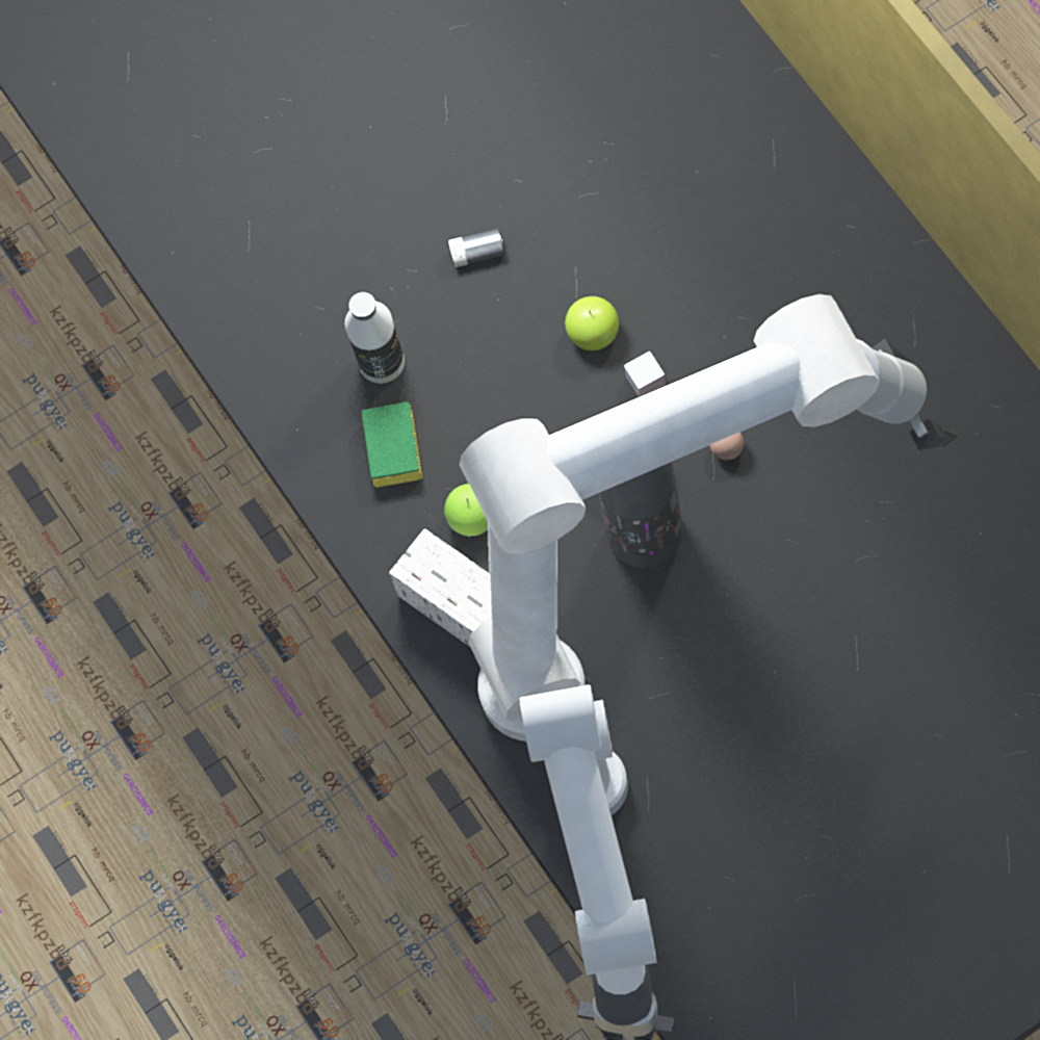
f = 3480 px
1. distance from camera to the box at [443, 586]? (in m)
3.98
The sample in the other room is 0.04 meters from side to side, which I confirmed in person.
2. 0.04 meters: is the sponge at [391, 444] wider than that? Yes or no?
yes
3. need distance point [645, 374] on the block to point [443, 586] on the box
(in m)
0.36
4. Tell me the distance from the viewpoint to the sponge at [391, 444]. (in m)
4.1
